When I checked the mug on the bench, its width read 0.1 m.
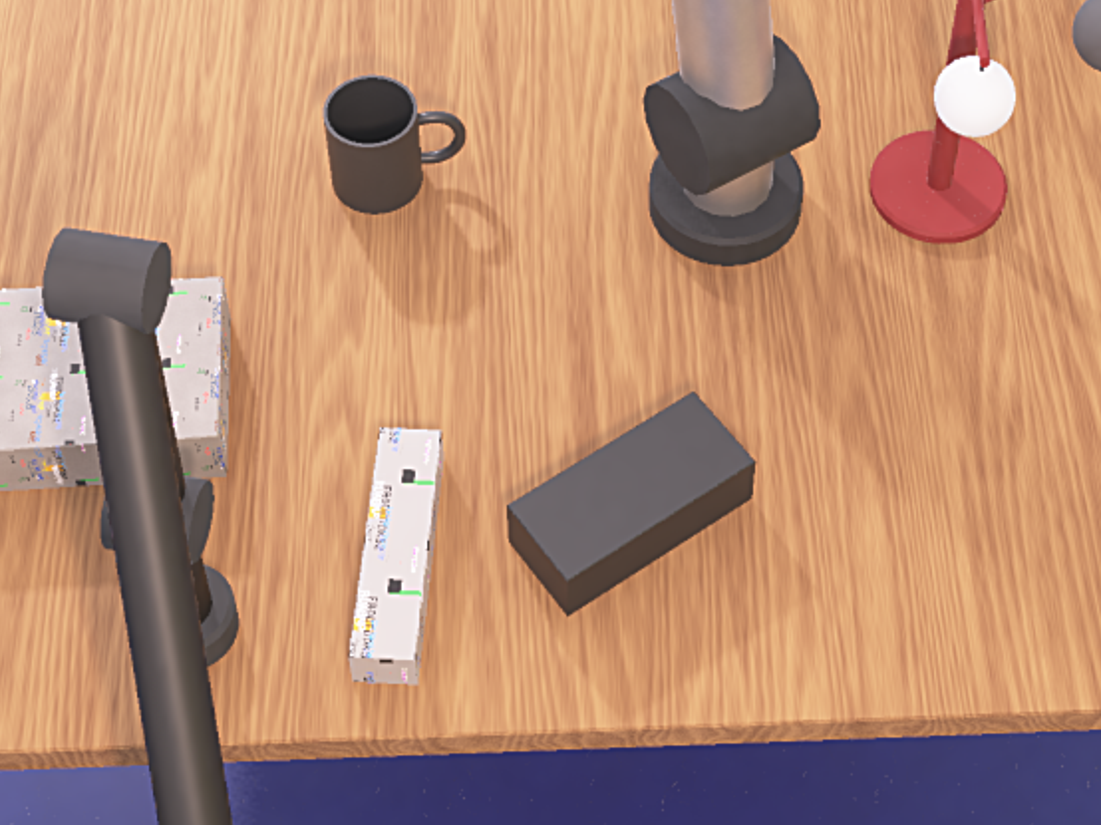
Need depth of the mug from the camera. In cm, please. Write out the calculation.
Physical span = 10.0 cm (from the question)
Edge pixels: (331, 94), (422, 181)
Span in the image = sqrt((422 - 331)**2 + (181 - 94)**2) = 126 px
Focal length ~ 2440 px
Depth = focal length * physical span / span in the image = 2440 * 10.0 / 126 = 193.7 cm
